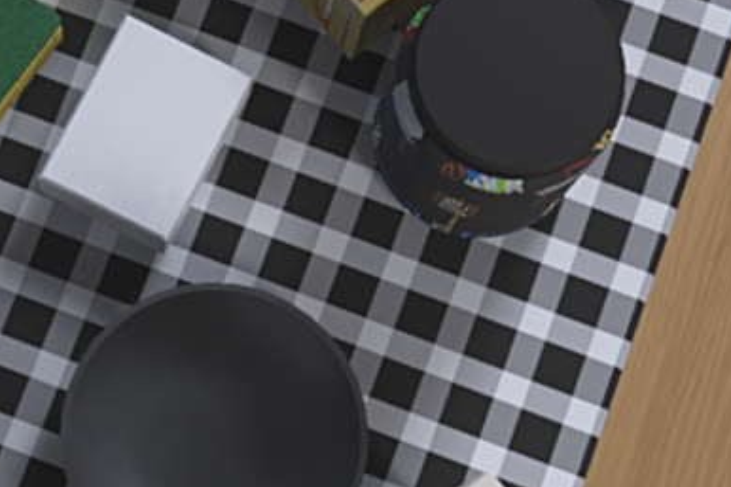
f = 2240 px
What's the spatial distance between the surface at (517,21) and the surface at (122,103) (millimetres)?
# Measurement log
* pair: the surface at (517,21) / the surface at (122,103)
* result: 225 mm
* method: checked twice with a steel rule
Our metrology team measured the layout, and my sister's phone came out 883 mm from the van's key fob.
225 mm
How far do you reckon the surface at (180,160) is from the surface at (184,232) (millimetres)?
roughly 52 mm
